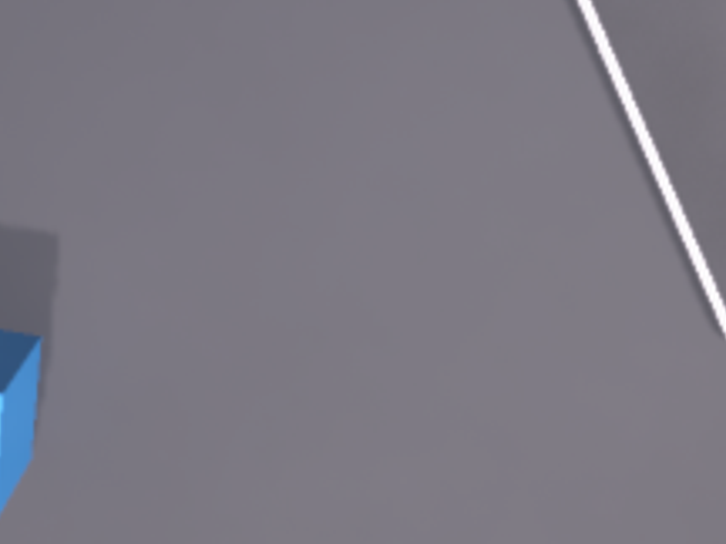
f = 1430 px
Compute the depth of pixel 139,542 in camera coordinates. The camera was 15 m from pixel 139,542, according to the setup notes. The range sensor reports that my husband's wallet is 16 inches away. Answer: 15 m can't be right. It looks like about 14.7 inches.
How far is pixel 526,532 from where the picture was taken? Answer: 14.5 inches
